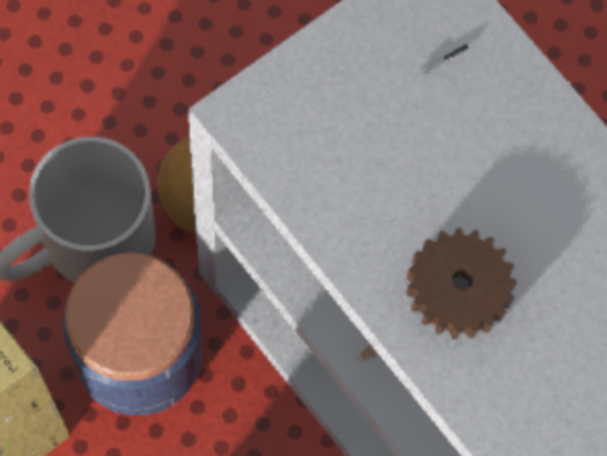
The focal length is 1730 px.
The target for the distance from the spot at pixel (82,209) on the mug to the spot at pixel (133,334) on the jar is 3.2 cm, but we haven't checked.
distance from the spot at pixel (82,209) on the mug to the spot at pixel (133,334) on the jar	15.4 cm
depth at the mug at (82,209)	113.9 cm
